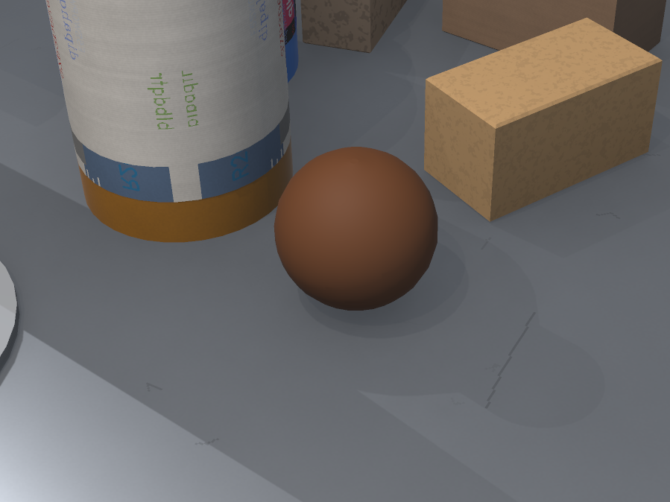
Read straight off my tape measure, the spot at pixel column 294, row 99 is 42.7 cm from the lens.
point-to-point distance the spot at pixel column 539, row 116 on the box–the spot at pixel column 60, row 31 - 13.6 cm.
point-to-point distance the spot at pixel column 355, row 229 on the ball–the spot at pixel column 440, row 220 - 6.5 cm.
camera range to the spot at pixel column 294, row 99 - 42.7 cm.
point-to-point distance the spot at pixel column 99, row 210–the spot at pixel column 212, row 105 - 5.7 cm.
